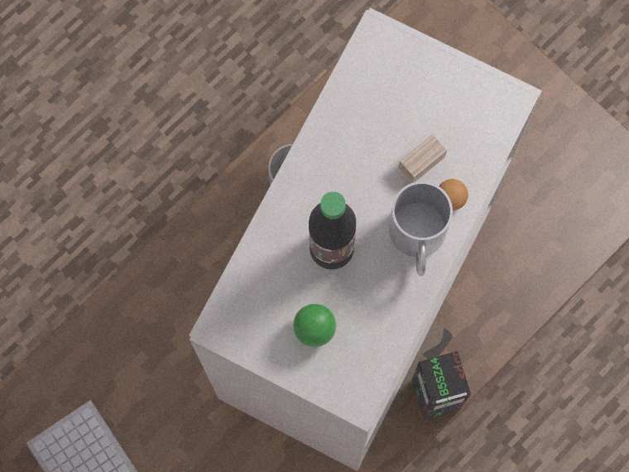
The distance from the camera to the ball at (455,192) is 2.03 m.
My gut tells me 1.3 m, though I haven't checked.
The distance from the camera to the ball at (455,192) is 2.03 m.
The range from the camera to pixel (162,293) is 2.65 m.
